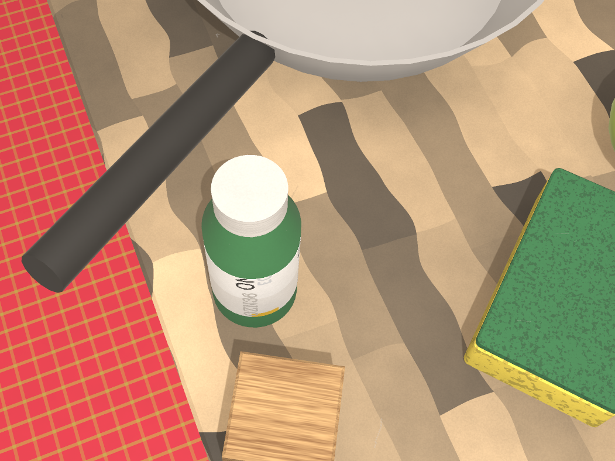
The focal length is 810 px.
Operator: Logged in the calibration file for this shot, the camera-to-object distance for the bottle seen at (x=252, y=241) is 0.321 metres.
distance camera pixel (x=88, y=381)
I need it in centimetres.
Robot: 114.3 cm
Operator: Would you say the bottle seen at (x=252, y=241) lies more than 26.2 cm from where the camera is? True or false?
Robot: true
